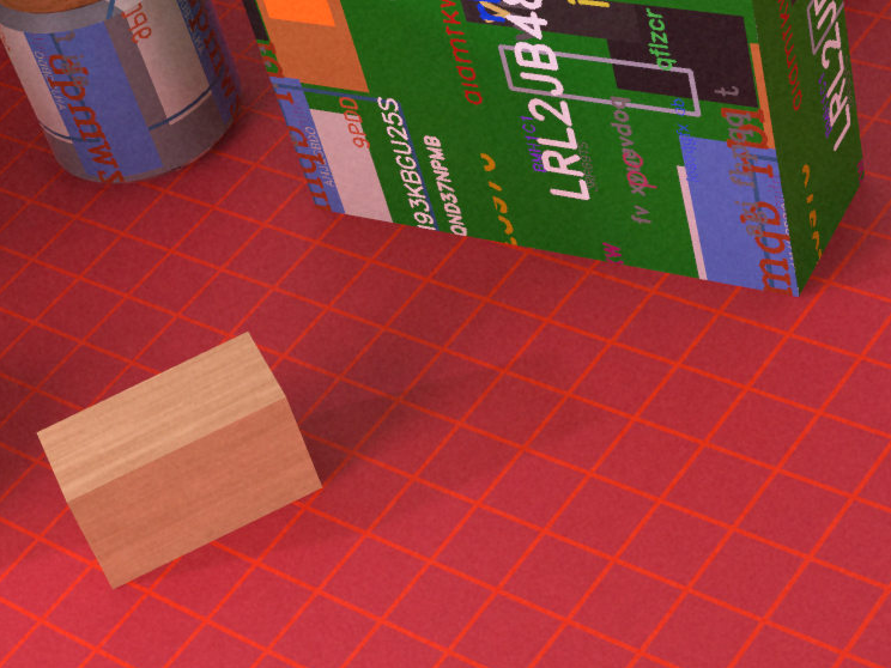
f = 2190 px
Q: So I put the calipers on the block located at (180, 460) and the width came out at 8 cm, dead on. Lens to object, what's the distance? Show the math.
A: Physical span = 8.0 cm (from the question)
Edge pixels: (72, 512), (289, 406)
Span in pixels = √((289 - 72)² + (512 - 406)²) = 242 px
Depth = focal length × physical span / span in pixels = 2190 × 8.0 / 242 = 72.4 cm
